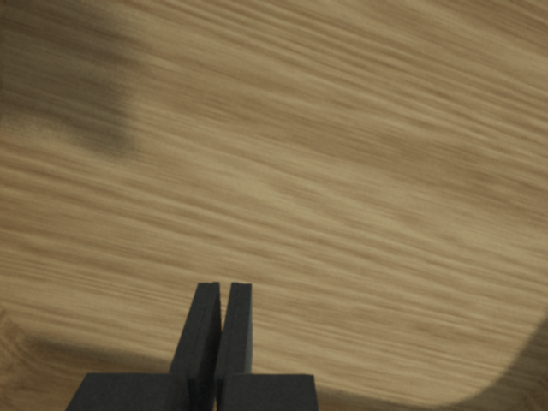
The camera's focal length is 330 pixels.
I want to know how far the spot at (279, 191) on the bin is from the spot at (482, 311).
~13 centimetres
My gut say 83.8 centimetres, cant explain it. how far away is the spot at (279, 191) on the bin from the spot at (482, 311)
Roughly 13 centimetres.
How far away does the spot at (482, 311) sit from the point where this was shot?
About 17.9 centimetres from the camera.
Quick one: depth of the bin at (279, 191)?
Depth: 14.7 centimetres.
